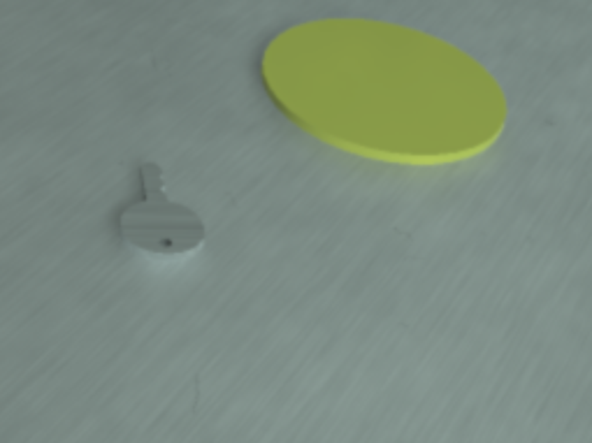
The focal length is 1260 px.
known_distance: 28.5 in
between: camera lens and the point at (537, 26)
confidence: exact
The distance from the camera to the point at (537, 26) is 28.5 in.
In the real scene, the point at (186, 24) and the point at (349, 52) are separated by 3.4 in, point to point.
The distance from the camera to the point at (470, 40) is 27.4 in.
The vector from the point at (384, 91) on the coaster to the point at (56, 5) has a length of 6.8 in.
